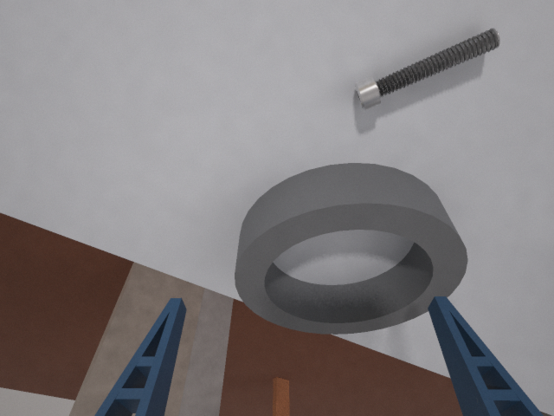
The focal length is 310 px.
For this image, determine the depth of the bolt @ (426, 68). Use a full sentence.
The distance from the camera to the bolt @ (426, 68) is 9.3 cm.
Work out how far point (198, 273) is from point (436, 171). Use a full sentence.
As the crow flies, point (198, 273) to point (436, 171) is 13.4 cm.
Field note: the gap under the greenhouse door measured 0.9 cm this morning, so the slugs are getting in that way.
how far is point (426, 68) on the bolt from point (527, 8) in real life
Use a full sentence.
Measured point to point, point (426, 68) on the bolt and point (527, 8) are 3.1 cm apart.
